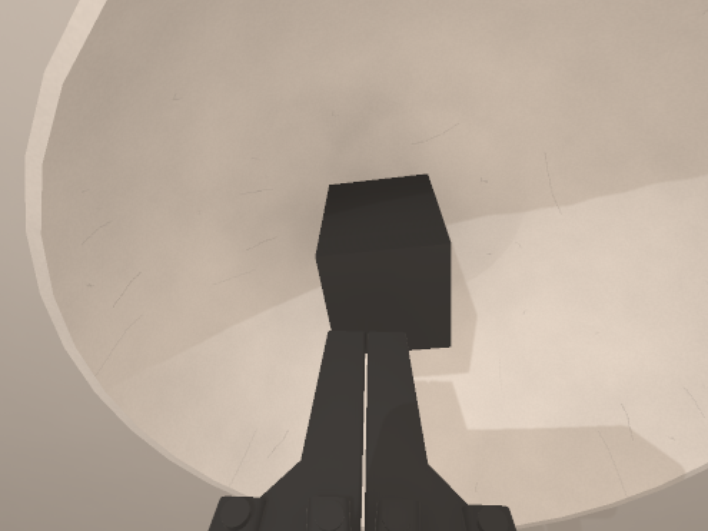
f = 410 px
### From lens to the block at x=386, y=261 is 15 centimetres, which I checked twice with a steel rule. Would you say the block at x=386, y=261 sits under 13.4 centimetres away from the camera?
No.

